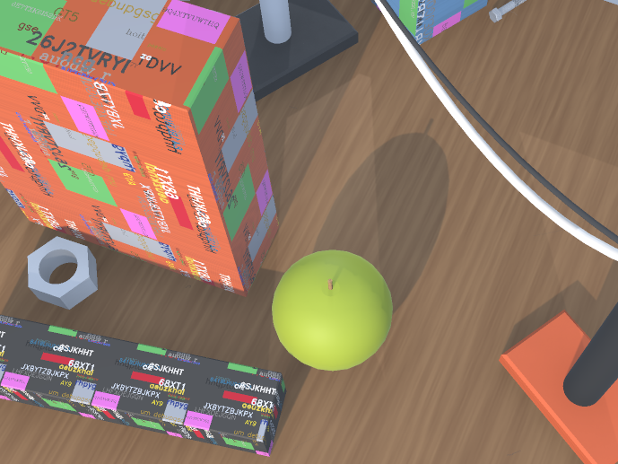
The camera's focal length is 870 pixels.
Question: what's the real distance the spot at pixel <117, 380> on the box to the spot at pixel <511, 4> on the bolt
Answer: ~40 centimetres

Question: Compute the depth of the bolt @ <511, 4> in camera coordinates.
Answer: ~66 centimetres

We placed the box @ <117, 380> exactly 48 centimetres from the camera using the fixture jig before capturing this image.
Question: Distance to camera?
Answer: 48 centimetres

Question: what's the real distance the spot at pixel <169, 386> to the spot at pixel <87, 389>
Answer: ~5 centimetres

